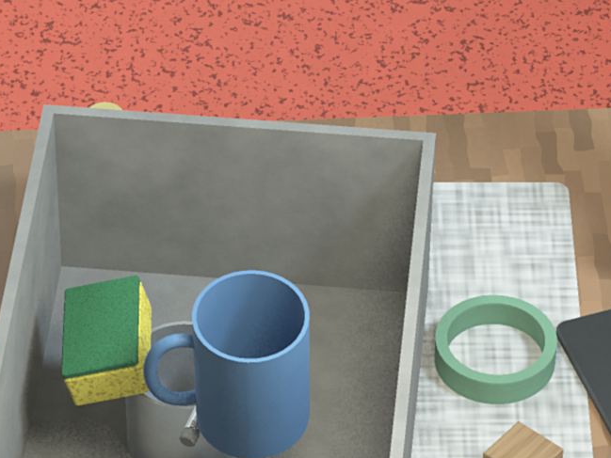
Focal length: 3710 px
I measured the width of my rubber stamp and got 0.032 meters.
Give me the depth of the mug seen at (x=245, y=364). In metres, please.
2.59 meters.
